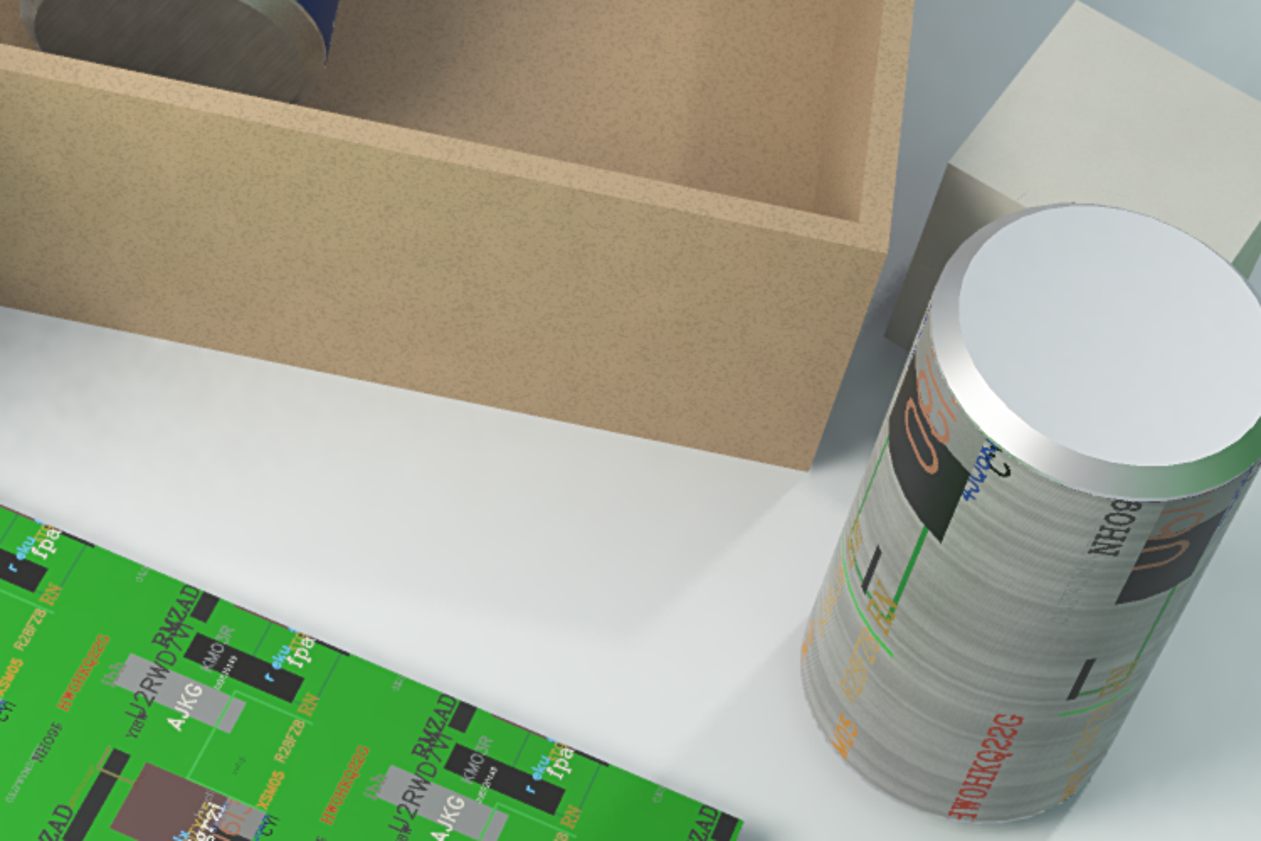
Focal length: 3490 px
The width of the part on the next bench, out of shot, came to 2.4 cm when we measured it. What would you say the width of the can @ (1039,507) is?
About 6.4 cm.
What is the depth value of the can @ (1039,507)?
About 61.1 cm.
